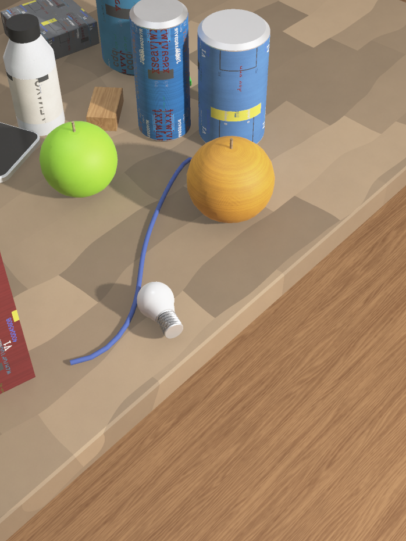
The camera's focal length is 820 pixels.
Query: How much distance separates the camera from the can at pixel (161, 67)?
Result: 75.5 cm.
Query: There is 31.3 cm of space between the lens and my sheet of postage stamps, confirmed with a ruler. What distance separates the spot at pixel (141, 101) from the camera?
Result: 79.4 cm.
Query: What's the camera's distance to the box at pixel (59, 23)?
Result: 91.9 cm.
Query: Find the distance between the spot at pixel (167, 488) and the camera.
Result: 132.4 cm.
